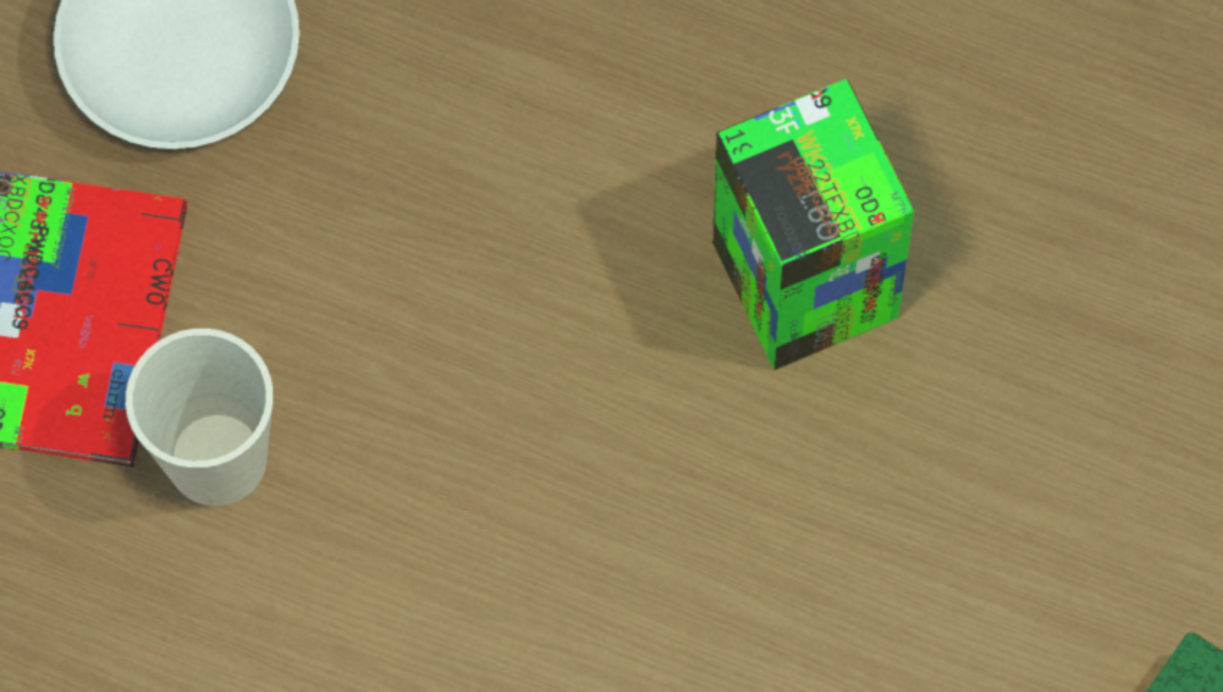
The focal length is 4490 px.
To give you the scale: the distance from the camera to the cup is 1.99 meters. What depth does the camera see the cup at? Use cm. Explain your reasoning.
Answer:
Depth ≈ 199.0 cm (as stated)
There's nothing to calculate: the depth is 199.0 cm.
